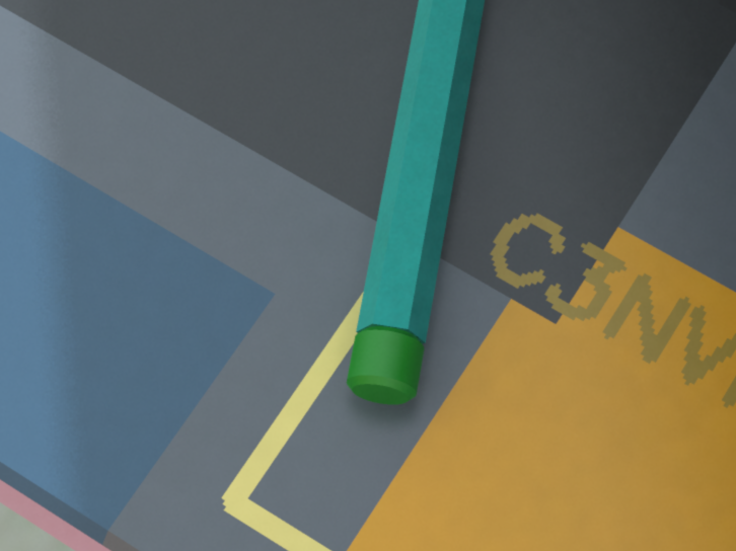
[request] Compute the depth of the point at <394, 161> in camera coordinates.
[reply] ~279 millimeters.
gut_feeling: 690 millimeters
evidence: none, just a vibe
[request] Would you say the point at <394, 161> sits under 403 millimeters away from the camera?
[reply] Yep.
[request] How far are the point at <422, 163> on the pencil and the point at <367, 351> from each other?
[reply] ~32 millimeters.
